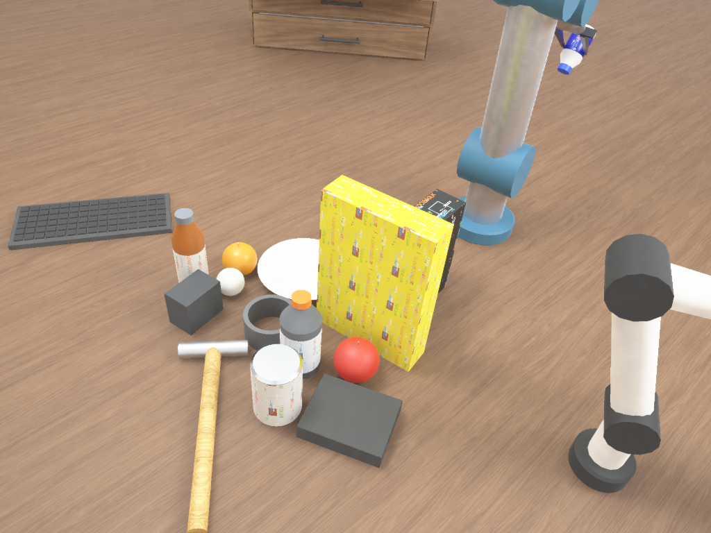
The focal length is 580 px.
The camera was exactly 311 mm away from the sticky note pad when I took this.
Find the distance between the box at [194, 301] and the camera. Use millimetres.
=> 949 mm.
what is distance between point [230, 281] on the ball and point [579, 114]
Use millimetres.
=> 1241 mm.
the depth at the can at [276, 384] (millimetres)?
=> 793 mm.
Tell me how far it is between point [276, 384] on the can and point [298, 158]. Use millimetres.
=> 774 mm.
